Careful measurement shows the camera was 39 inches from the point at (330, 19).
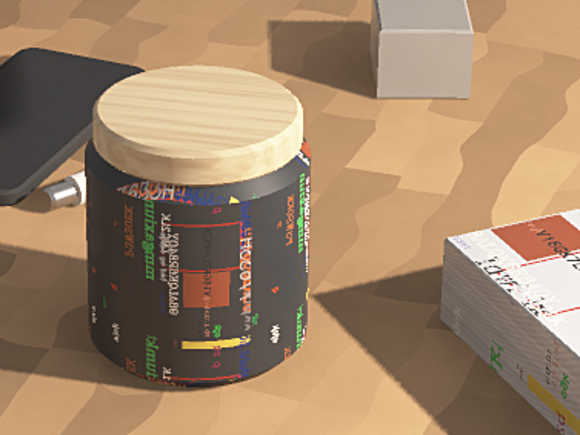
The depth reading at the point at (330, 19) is 39 inches.
